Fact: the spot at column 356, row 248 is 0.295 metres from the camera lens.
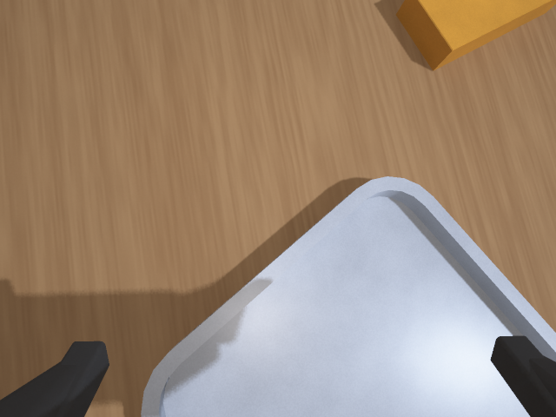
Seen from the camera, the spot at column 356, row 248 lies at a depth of 0.295 metres.
